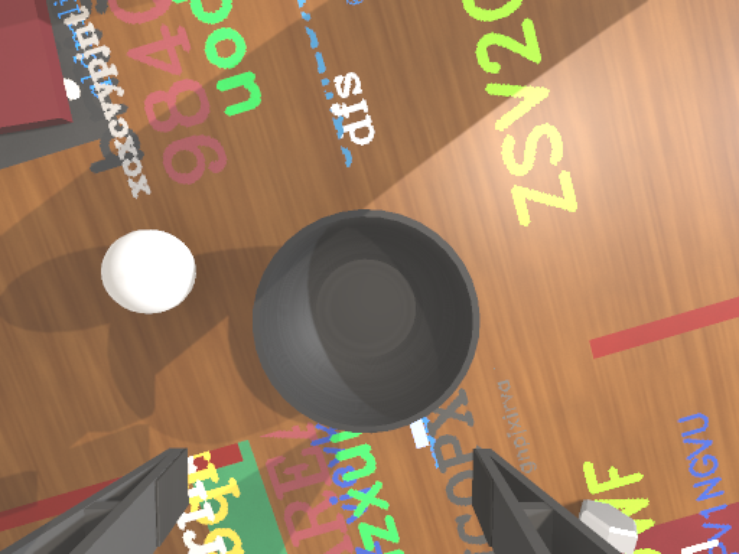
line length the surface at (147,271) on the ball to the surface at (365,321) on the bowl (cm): 10.2
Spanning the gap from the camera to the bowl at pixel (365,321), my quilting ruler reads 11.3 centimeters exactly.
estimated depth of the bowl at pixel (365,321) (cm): 11.3
